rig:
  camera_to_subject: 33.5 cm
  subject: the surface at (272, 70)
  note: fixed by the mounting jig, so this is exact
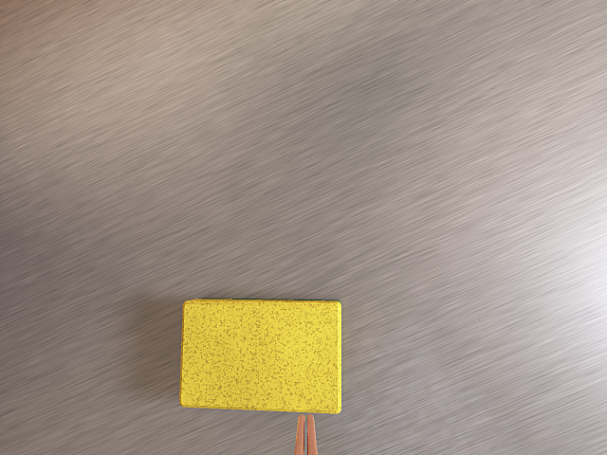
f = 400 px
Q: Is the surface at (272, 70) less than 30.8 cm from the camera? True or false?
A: False
